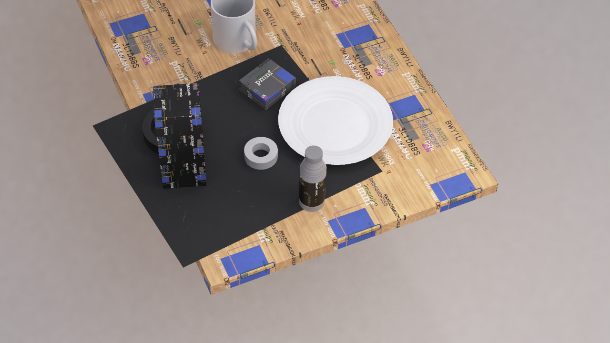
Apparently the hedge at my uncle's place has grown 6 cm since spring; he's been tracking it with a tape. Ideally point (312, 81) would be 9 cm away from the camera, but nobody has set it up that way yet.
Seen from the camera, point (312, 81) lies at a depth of 226 cm.
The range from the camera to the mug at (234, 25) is 227 cm.
